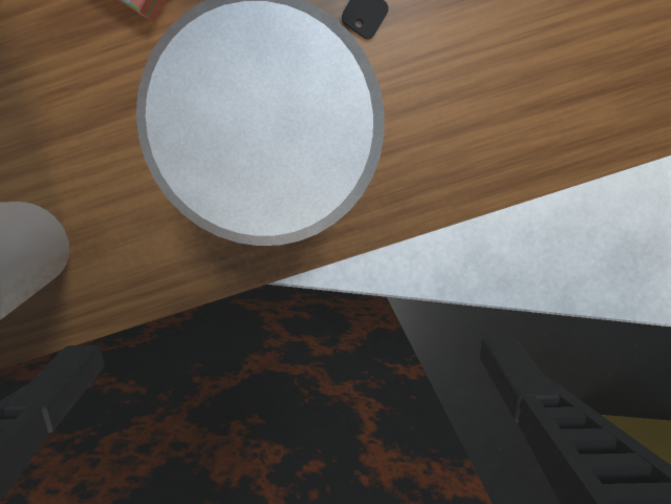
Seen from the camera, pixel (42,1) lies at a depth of 218 millimetres.
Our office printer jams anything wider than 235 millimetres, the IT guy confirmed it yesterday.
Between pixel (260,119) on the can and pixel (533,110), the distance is 175 millimetres.
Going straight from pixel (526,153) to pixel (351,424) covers 501 millimetres.
